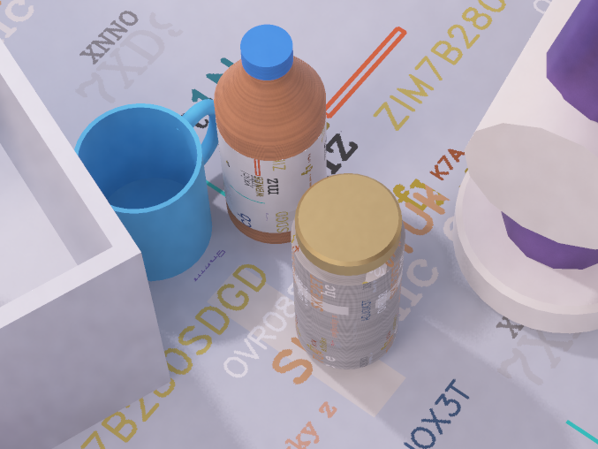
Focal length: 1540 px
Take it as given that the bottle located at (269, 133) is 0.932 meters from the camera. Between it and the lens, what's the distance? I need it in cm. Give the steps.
Distance from the camera ≈ 93.2 cm, as given
So the depth is 93.2 cm.
